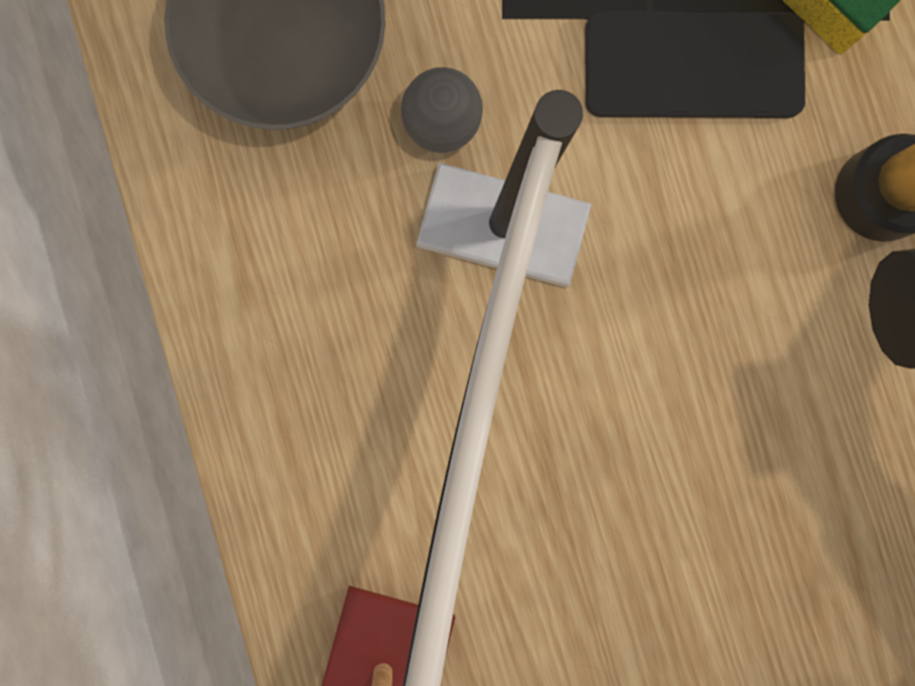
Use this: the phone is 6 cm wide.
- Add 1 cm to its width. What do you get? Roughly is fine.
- 7 cm
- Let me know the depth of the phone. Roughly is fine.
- 49 cm
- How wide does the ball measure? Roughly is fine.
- 4 cm
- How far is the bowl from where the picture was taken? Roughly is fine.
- 49 cm
